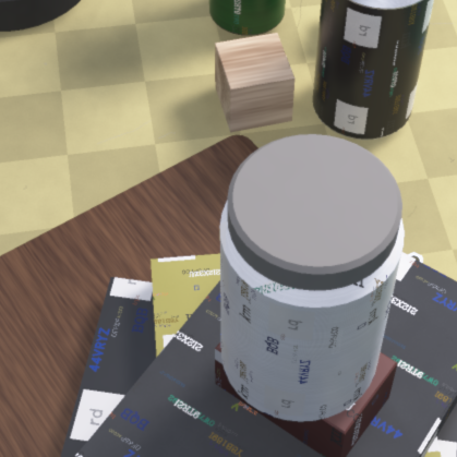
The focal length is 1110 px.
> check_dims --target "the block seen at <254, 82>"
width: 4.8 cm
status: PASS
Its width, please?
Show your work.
Physical span = 4.8 cm (as stated)
No estimate is needed, so the answer is 4.8 cm.
